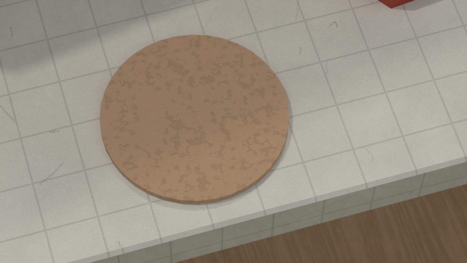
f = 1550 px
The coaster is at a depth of 73.6 centimeters.
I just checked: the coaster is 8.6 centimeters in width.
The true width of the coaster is 8.6 centimeters.
